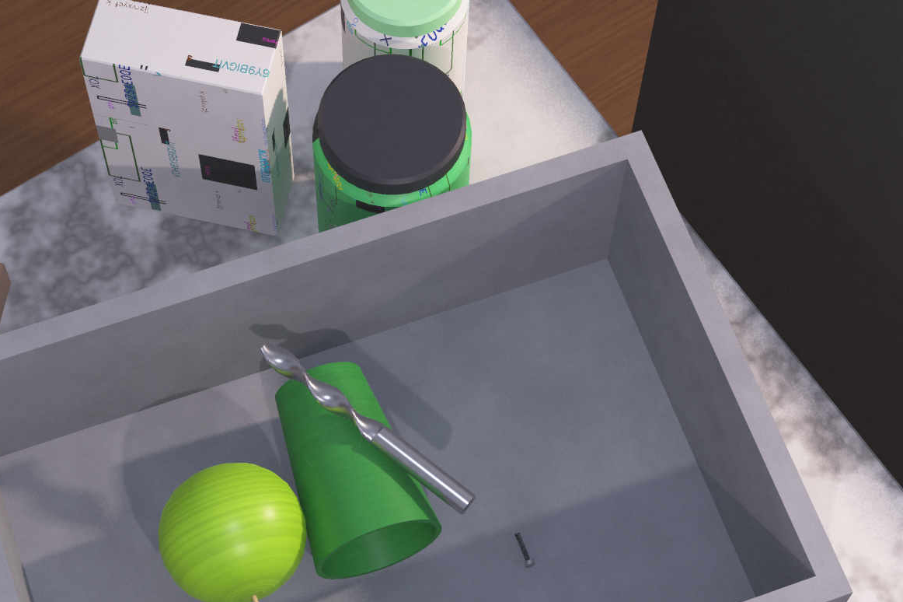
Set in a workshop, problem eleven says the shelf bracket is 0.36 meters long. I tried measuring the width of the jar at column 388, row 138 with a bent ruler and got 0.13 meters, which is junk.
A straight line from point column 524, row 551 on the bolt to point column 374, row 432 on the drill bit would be 0.11 meters long.
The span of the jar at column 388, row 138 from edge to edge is 0.08 meters.
